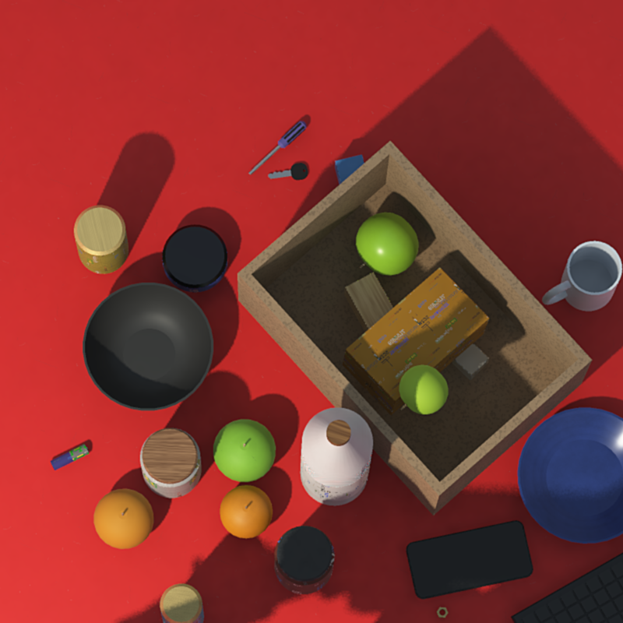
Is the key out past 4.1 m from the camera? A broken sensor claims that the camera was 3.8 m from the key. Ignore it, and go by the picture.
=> Yes
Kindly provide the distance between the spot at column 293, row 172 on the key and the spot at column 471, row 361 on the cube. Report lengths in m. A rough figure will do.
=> ~0.3 m
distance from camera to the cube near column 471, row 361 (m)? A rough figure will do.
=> ~5 m
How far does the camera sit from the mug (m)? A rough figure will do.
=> ~5.1 m
